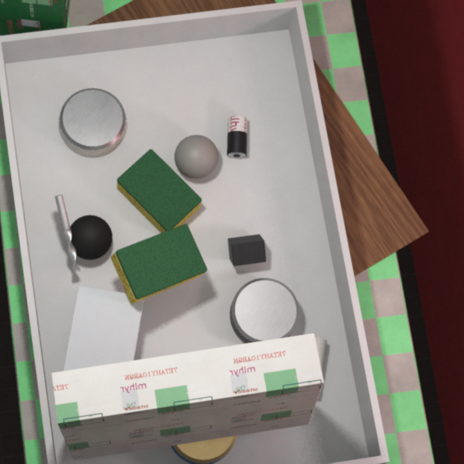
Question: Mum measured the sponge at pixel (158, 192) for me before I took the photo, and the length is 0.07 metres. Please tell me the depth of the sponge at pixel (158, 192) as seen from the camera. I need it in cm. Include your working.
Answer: Physical size = 7.0 cm (from the question)
Edges: (131, 166), (186, 220)
Apparent size = √((186 - 131)² + (220 - 166)²) = 77 px
Focal length ≈ 1340 px
Depth = focal length · physical size / apparent size = 1340 · 7.0 / 77 = 121.8 cm
